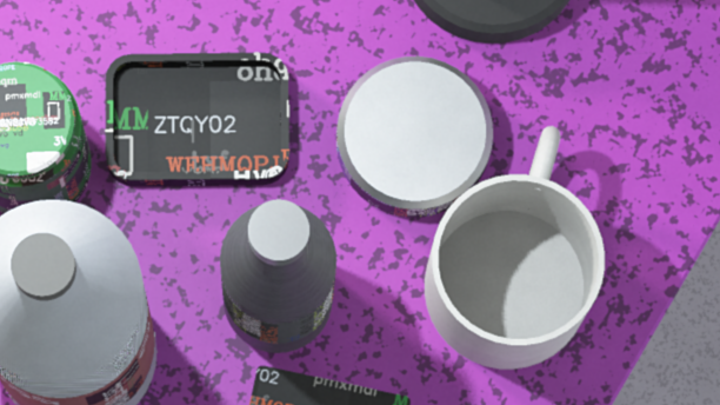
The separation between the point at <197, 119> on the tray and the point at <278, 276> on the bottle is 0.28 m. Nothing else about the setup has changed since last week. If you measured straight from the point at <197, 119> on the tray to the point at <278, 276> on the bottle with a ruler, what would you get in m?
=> 0.28 m.
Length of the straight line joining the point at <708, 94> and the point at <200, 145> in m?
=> 0.36 m.
